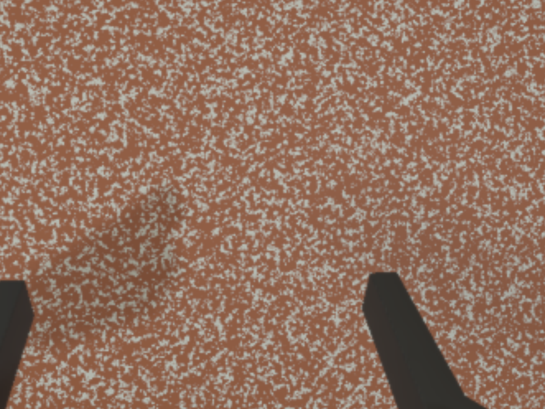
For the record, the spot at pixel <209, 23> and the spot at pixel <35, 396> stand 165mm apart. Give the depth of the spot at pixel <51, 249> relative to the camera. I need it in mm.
193mm
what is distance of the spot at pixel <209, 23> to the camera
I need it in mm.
191mm
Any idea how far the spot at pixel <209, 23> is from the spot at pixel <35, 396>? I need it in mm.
165mm
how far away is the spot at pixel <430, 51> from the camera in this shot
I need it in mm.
212mm
